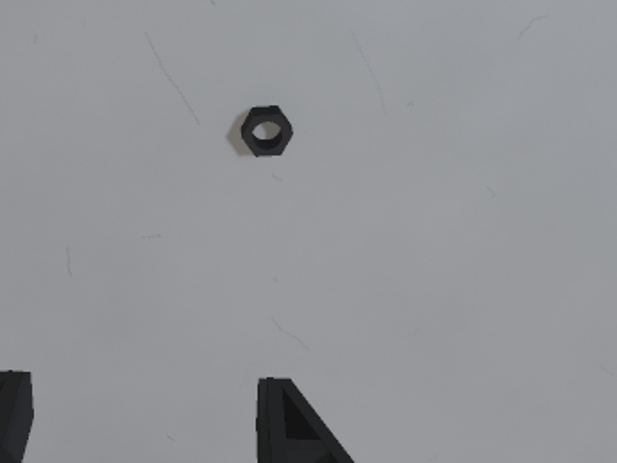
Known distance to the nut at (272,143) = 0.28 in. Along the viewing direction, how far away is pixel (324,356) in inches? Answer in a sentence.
It's roughly 13.3 in from the lens.
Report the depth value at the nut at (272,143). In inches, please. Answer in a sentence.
0.28 in can't be right. It looks like about 11.5 in.
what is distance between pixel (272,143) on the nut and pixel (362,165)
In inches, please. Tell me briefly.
Somewhere around 1.1 in.
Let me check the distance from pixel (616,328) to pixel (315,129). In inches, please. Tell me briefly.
Around 4.9 in, point to point.
